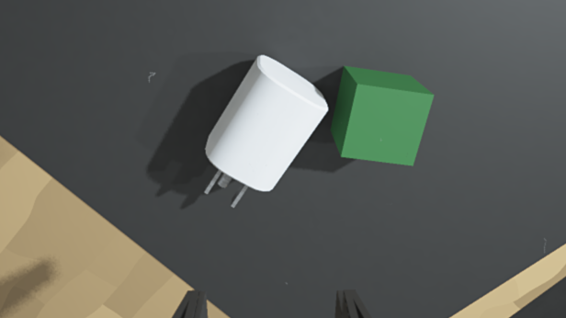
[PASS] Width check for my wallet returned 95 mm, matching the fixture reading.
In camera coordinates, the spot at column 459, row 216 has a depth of 232 mm.
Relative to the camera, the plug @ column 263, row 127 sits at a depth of 168 mm.
